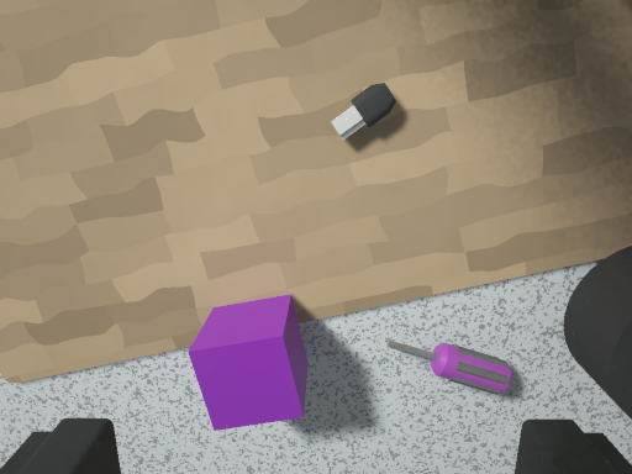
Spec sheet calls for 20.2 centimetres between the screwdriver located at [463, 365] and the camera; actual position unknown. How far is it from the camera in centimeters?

26.4 centimetres

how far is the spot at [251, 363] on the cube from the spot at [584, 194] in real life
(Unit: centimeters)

21.1 centimetres

